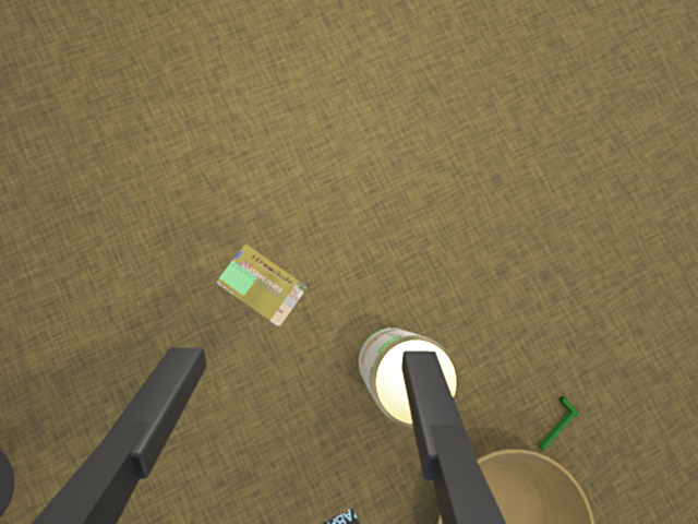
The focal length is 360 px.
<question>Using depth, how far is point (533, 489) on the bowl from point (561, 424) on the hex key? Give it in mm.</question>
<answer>76</answer>
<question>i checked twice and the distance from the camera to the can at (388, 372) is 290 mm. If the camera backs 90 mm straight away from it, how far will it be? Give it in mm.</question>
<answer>380</answer>
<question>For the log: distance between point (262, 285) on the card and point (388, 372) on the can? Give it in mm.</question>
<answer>180</answer>
